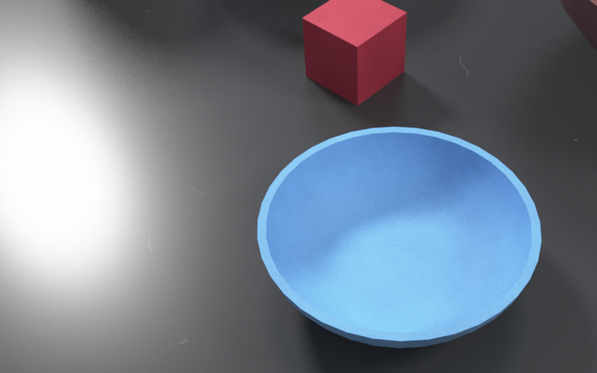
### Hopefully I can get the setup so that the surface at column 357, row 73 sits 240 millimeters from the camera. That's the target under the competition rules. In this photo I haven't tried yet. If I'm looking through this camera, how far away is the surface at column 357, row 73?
351 millimeters

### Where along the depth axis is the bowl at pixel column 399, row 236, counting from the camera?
306 millimeters

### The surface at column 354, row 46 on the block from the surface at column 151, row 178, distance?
100 millimeters

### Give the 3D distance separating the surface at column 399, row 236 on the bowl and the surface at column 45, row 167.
153 millimeters

